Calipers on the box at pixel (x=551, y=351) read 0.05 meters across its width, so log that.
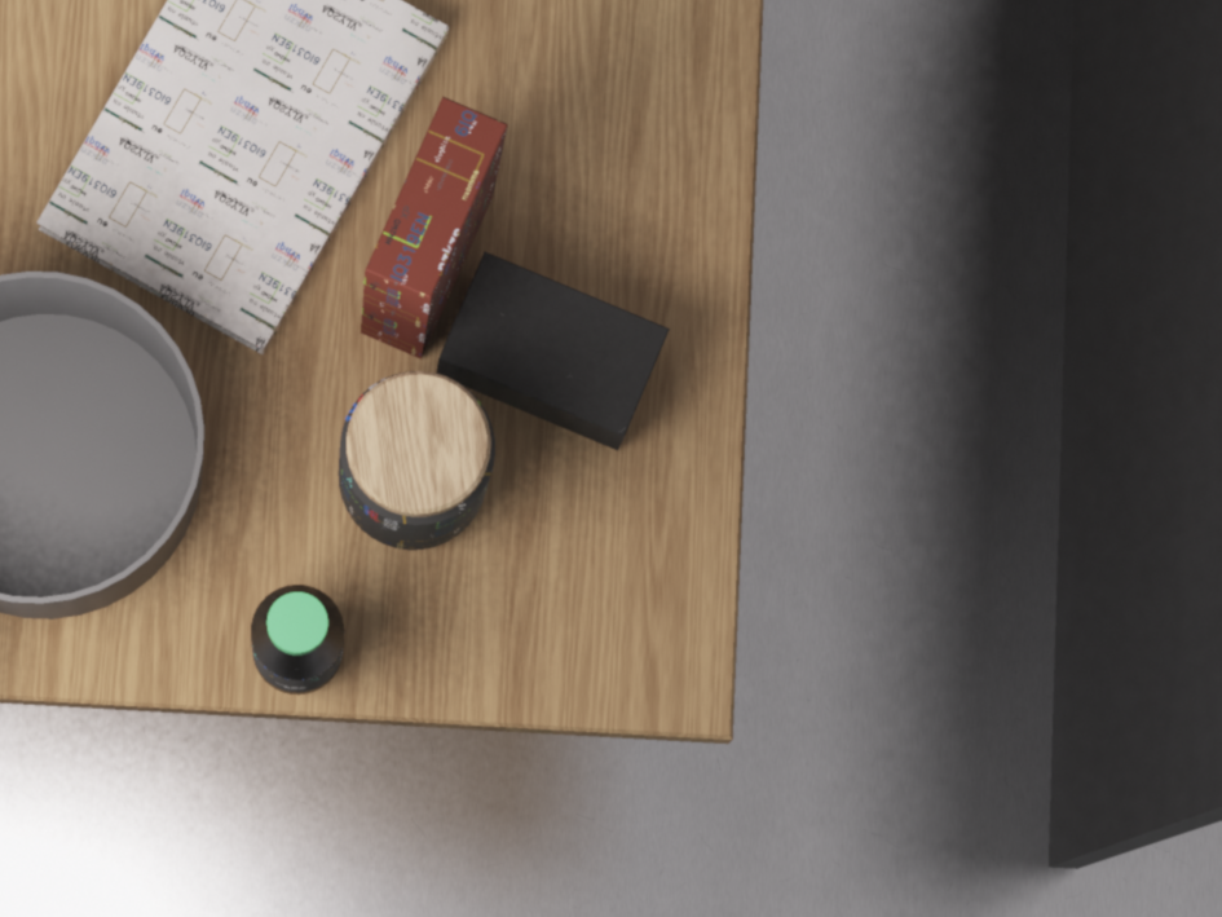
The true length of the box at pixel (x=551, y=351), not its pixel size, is 0.08 meters.
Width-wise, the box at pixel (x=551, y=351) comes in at 0.05 meters.
